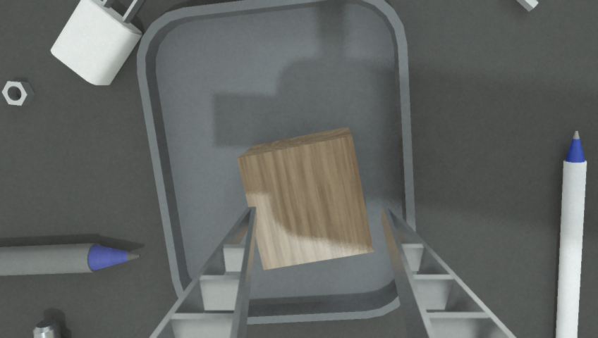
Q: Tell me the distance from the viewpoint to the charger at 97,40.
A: 21.1 cm
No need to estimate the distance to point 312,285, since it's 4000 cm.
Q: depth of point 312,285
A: 4000 cm can't be right. It looks like about 24.8 cm.
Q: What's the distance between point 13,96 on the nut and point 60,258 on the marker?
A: 9.7 cm
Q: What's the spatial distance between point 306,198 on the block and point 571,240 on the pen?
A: 14.9 cm
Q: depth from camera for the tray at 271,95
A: 22.7 cm
